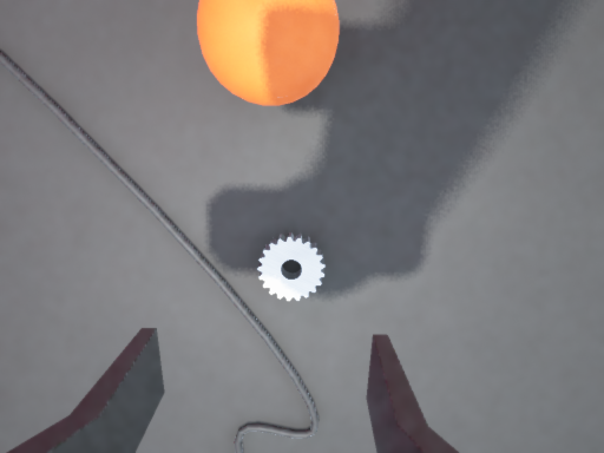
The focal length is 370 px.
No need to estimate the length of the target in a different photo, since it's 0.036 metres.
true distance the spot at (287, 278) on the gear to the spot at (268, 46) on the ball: 0.131 metres
